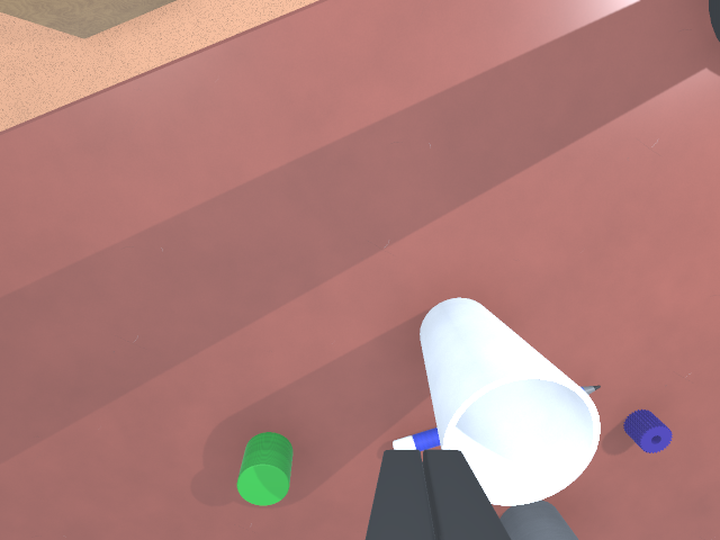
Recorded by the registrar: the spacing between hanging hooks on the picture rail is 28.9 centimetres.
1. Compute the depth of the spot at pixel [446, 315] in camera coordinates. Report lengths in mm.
271 millimeters.
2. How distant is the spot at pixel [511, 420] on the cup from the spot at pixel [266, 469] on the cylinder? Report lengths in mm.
154 millimeters.
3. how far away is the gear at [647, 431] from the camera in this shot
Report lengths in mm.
313 millimeters.
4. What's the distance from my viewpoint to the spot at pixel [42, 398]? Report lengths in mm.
297 millimeters.
